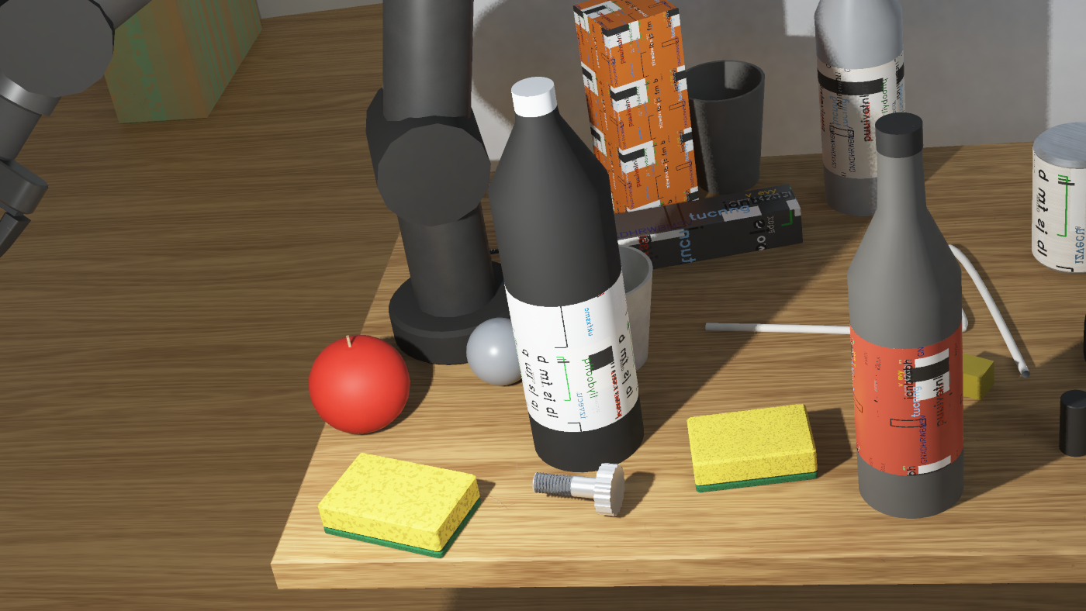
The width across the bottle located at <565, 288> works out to 0.09 metres.
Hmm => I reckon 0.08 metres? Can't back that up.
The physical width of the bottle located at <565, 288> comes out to 0.09 metres.
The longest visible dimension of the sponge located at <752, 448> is 0.09 metres.
